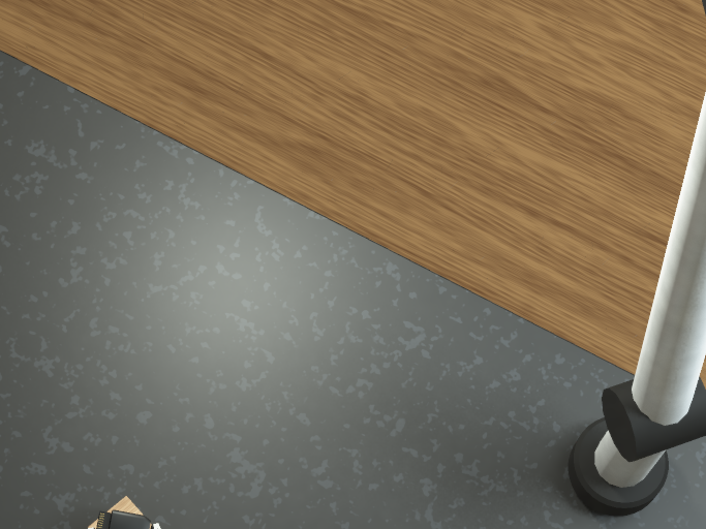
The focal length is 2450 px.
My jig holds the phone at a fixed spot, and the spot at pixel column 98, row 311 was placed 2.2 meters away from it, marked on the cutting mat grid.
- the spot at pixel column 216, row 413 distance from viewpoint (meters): 2.18
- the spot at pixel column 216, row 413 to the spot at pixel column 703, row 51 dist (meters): 1.33
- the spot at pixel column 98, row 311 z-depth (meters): 2.2
